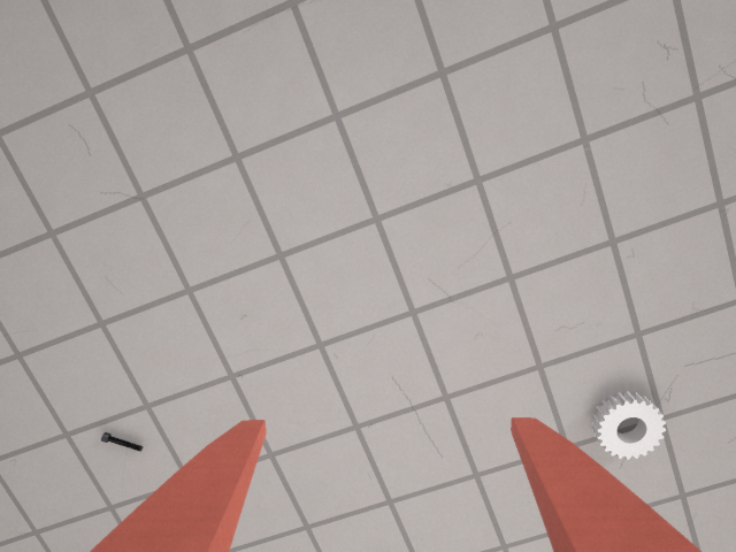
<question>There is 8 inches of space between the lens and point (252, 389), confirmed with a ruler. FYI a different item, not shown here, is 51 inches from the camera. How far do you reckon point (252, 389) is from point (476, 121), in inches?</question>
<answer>Roughly 5 inches</answer>
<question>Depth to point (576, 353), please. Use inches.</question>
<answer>Roughly 7.7 inches</answer>
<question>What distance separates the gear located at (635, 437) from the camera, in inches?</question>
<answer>Roughly 7.8 inches</answer>
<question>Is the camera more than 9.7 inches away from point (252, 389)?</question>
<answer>No</answer>
